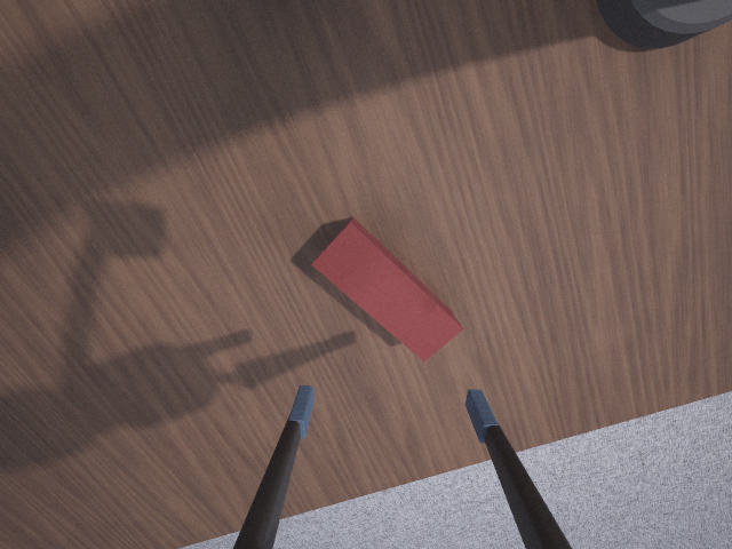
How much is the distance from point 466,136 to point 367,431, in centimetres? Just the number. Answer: 25.1
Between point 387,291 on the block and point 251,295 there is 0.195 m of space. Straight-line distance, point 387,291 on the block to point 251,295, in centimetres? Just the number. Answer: 19.5
